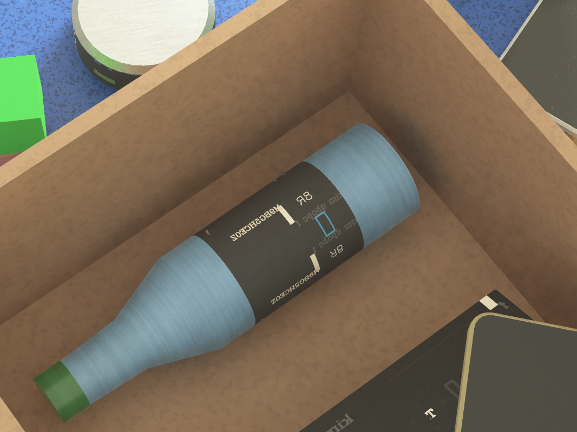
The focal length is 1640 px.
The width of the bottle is 0.06 meters.
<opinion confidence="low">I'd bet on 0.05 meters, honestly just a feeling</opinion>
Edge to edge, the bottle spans 0.06 meters.
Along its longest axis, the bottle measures 0.23 meters.
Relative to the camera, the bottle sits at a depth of 0.88 meters.
